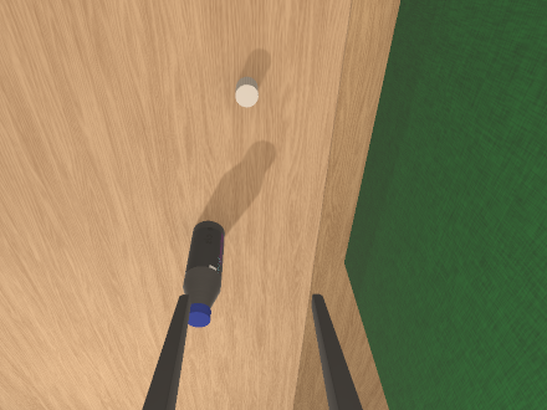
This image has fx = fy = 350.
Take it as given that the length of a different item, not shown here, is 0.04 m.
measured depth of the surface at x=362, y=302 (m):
1.45
